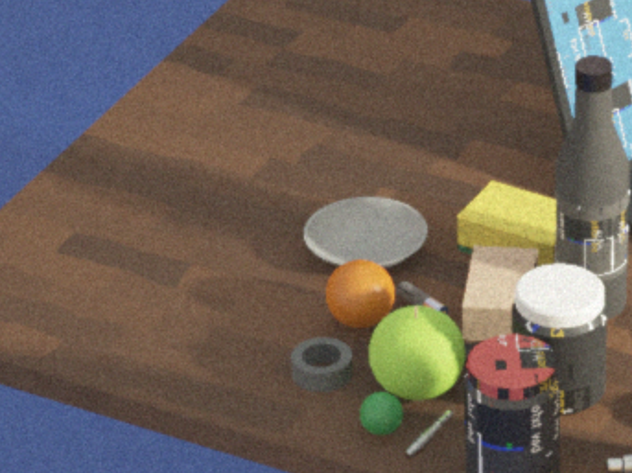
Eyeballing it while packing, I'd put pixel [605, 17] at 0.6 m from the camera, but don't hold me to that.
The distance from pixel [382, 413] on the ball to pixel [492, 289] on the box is 0.18 m.
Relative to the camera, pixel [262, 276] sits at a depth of 2.49 m.
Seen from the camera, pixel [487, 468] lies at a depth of 2.21 m.
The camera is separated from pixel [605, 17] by 2.54 m.
